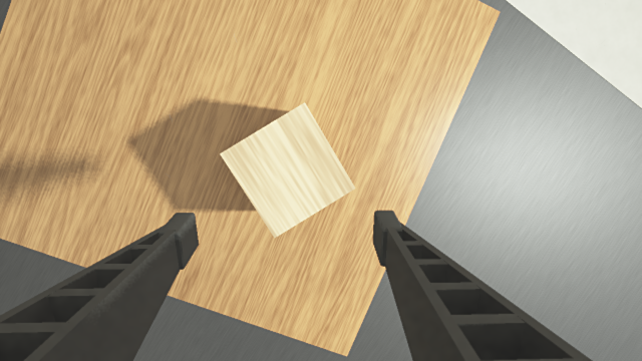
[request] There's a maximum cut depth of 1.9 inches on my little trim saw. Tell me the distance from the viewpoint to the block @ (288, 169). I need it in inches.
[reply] 8.4
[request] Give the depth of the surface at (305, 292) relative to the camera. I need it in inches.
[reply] 12.3
